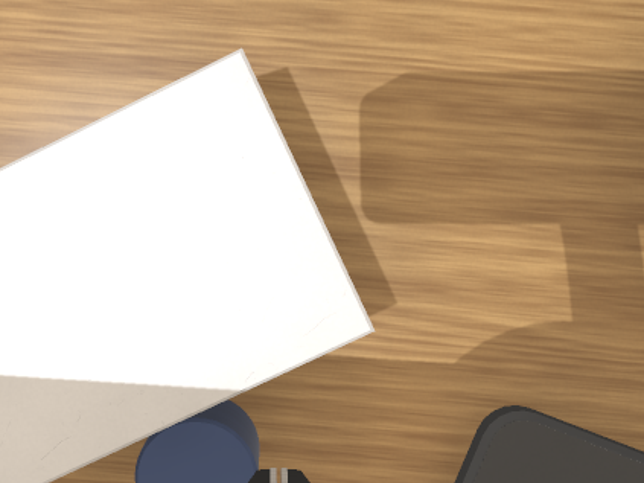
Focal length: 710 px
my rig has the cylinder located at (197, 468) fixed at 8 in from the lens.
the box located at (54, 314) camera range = 7 in
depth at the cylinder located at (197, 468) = 8 in
